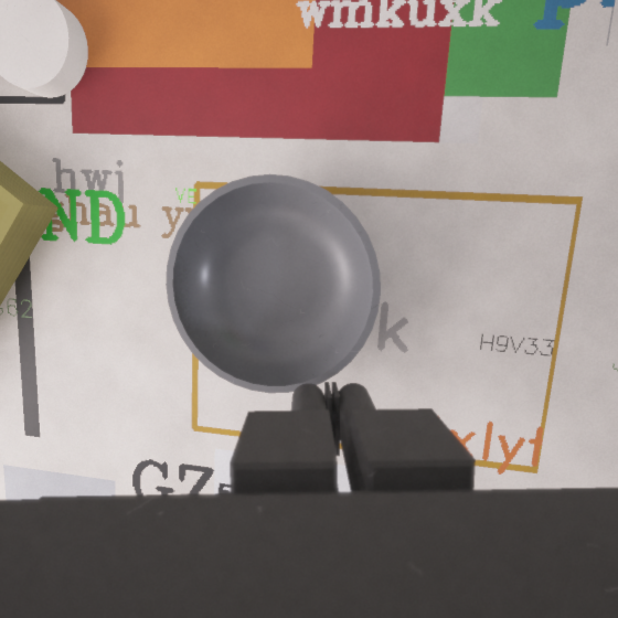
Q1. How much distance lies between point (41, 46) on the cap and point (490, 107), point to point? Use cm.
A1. Taking depth into account, point (41, 46) on the cap and point (490, 107) are 18.6 cm apart.

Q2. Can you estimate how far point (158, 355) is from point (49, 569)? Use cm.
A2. The vector from point (49, 569) to point (158, 355) has a length of 14.4 cm.

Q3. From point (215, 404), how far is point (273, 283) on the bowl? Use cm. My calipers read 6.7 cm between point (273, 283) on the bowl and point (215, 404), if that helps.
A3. The Euclidean distance from point (273, 283) on the bowl to point (215, 404) measures 6.7 cm.

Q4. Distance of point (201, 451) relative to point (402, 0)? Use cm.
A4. A straight line from point (402, 0) to point (201, 451) would be 21.5 cm long.

